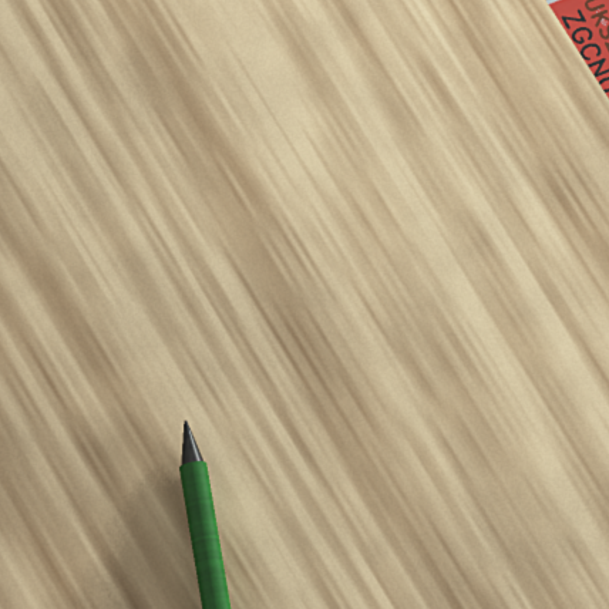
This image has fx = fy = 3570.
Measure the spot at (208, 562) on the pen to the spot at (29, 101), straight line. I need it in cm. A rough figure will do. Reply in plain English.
I get 17 cm.

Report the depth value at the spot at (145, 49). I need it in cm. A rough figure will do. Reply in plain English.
Around 120 cm.

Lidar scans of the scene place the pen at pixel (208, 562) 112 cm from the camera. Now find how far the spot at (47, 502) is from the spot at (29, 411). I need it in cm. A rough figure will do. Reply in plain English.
I get 3 cm.

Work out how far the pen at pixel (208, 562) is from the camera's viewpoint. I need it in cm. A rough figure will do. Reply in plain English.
You said it's 112 cm.

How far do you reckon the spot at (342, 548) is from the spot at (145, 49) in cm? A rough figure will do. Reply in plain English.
Straight line: 18 cm.

